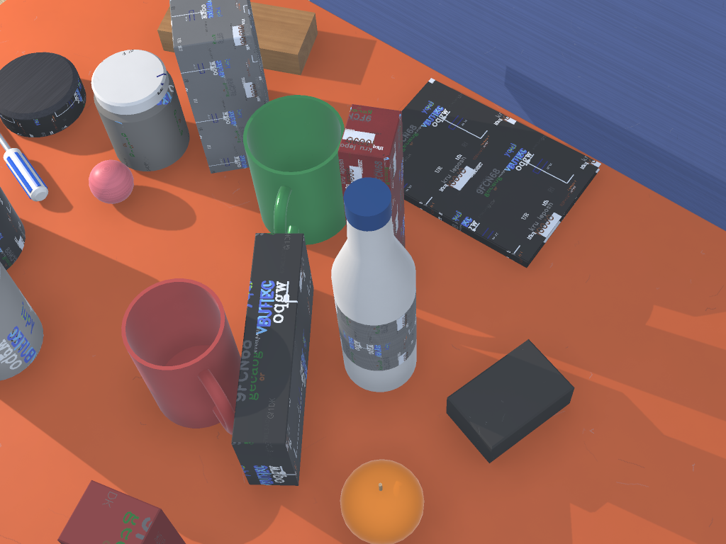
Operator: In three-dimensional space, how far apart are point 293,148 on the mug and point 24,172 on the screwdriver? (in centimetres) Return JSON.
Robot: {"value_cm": 25.2}
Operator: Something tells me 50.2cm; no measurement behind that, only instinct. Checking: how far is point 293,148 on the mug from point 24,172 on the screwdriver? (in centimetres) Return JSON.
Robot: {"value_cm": 25.2}
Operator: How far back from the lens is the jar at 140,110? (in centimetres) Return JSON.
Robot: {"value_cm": 86.5}
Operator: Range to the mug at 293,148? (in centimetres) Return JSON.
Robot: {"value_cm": 89.8}
